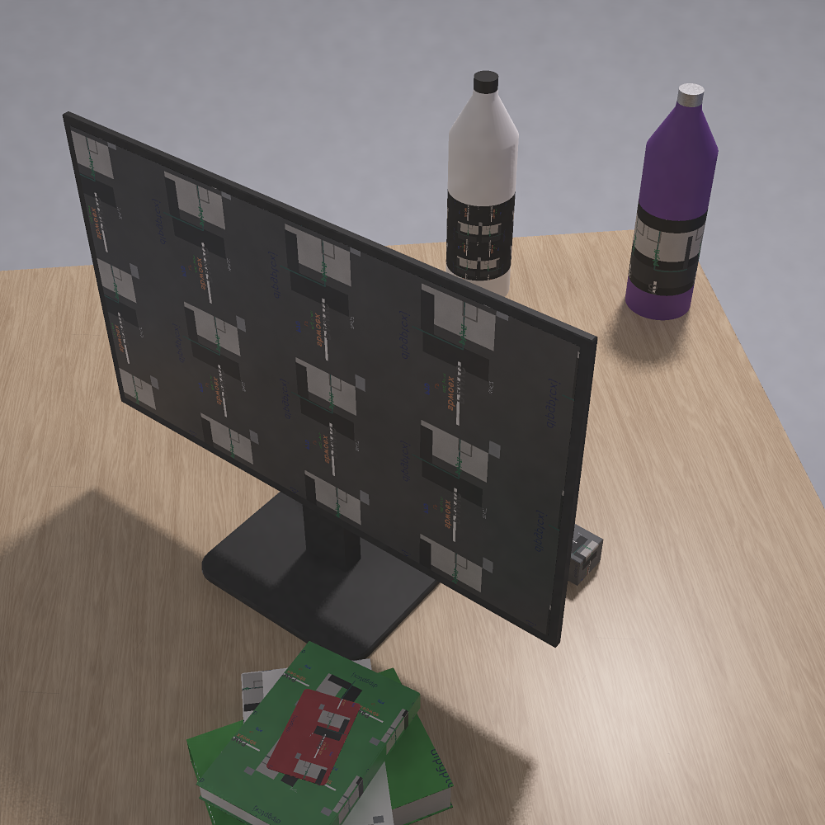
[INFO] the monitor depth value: 1121 millimetres
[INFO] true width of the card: 52 millimetres
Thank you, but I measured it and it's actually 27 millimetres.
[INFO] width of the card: 27 millimetres
